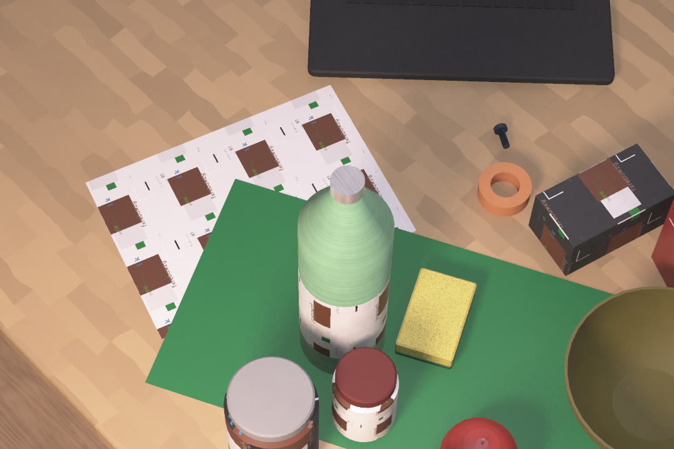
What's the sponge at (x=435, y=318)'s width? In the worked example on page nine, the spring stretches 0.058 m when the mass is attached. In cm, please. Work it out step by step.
Distance from the camera ≈ 161.9 cm
Opposite edges: (407, 309), (464, 327)
Span in the image = √((464 − 407)² + (327 − 309)²) = 60 px
Focal length ≈ 1580 px
Physical span = distance from the camera × span in the image / focal length = 161.9 × 60 / 1580 = 6.1 cm
